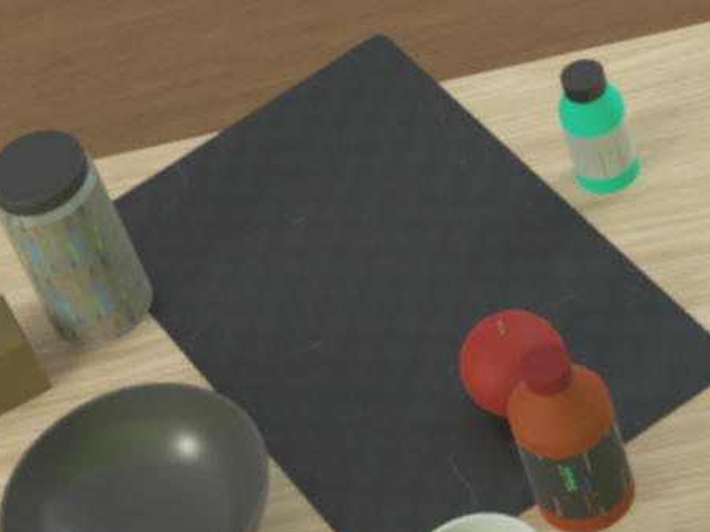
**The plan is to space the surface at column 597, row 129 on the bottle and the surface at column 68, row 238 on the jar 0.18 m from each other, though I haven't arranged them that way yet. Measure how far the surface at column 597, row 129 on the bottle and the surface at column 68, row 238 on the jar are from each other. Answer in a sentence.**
The vector from the surface at column 597, row 129 on the bottle to the surface at column 68, row 238 on the jar has a length of 0.36 m.

